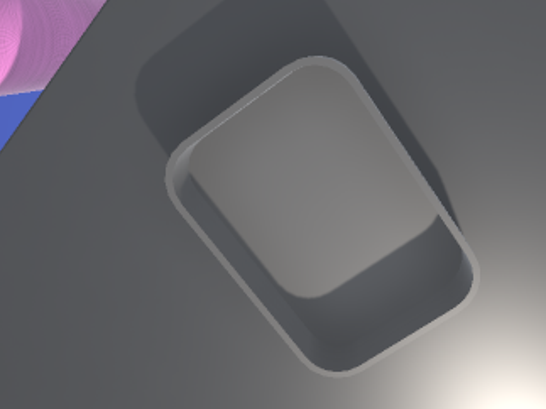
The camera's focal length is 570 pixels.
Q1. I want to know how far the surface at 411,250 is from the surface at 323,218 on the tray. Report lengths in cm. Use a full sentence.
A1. The straight-line distance between the surface at 323,218 on the tray and the surface at 411,250 is 6.2 cm.

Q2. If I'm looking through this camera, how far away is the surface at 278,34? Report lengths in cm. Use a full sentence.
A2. The camera is separated from the surface at 278,34 by 34 cm.

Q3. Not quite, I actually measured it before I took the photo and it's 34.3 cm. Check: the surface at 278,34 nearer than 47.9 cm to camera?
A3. yes

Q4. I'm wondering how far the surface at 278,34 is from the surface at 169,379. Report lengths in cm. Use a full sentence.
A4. The 3D distance between the surface at 169,379 and the surface at 278,34 comes to 25.1 cm.

